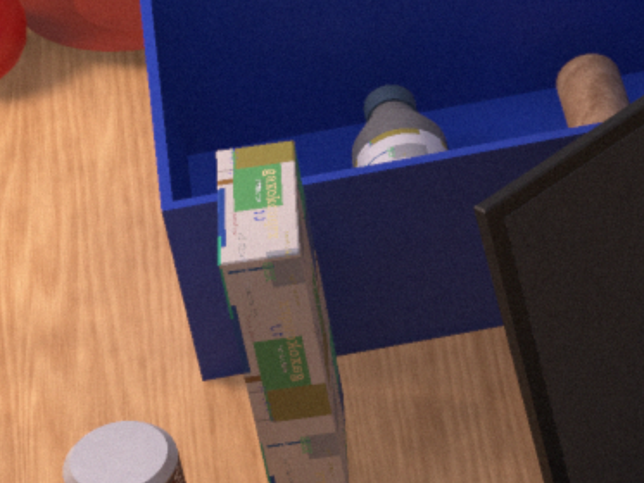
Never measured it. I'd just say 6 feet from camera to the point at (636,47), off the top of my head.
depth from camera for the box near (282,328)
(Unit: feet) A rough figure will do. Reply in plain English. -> 4 feet from the camera.
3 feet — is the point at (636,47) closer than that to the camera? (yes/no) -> no
